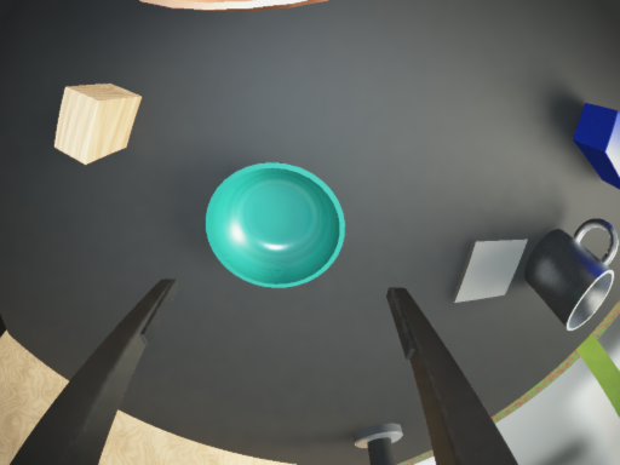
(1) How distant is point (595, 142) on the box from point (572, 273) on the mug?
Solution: 118 millimetres
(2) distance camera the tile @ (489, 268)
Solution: 211 millimetres
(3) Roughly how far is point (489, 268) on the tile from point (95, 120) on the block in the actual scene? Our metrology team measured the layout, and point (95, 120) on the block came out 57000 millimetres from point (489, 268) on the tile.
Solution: That 57000 millimetres doesn't fit this picture. I'd estimate 316 millimetres.
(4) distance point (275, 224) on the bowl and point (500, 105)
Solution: 189 millimetres
